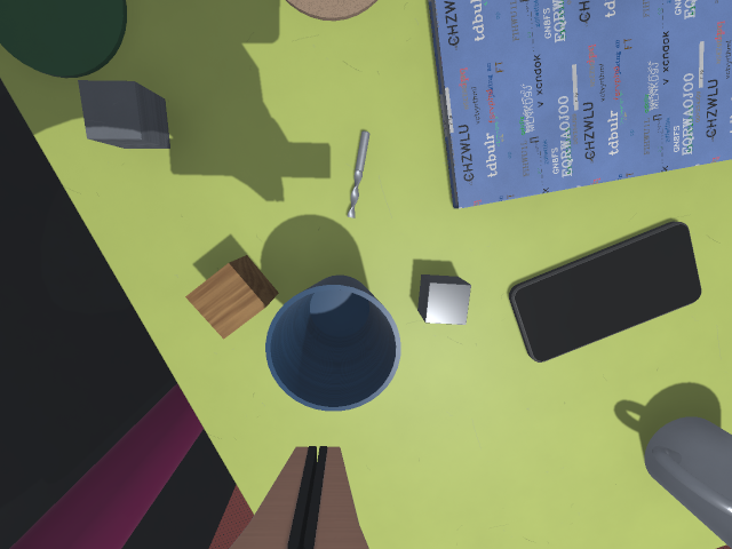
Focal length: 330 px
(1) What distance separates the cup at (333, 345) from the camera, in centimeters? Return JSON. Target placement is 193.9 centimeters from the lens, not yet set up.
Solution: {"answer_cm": 26.5}
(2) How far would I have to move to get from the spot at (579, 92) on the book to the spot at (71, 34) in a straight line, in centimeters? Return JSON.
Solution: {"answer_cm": 36.3}
